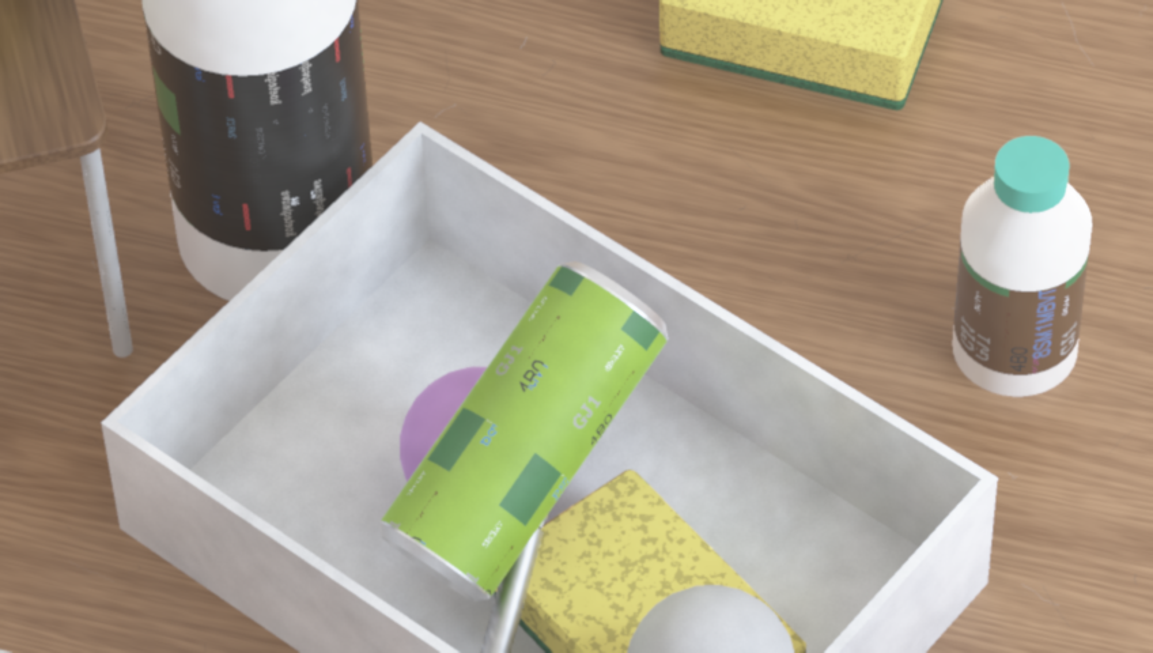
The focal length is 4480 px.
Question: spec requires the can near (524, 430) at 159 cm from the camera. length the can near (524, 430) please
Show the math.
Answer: Depth ~ 176.2 cm
Endpoints: (427, 570), (622, 288)
Apparent span = sqrt((622 - 427)**2 + (570 - 288)**2) = 343 px
Physical span = depth * apparent span / focal length = 176.2 * 343 / 4480 = 13.5 cm
